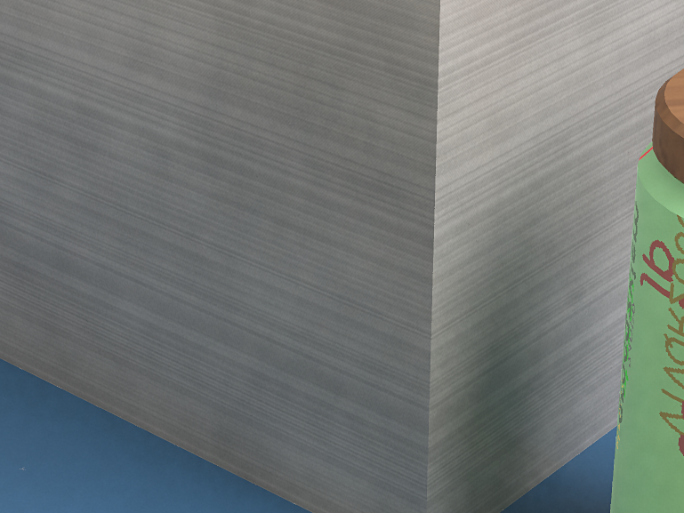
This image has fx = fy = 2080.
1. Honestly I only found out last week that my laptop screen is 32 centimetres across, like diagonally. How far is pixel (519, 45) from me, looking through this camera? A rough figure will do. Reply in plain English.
Along the camera's viewing axis, pixel (519, 45) is 55 centimetres out.
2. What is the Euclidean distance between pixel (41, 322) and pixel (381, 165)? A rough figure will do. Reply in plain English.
The direct distance between pixel (41, 322) and pixel (381, 165) works out to 17 centimetres.
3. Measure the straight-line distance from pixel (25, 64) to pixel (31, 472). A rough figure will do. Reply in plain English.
Taking depth into account, pixel (25, 64) and pixel (31, 472) are 12 centimetres apart.
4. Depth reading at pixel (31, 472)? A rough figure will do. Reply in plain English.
Pixel (31, 472) has a depth from the camera of 64 centimetres.
